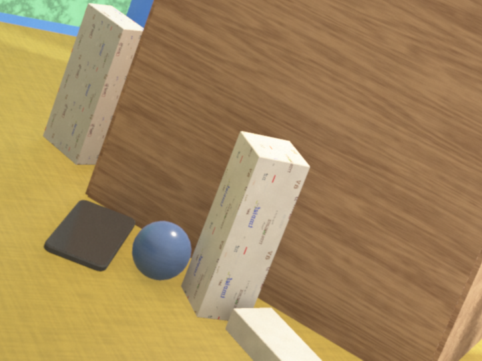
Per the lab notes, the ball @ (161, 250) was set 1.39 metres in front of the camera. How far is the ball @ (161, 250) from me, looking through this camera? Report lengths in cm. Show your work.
Depth ≈ 139.0 cm (from the question)
So the depth is 139.0 cm.
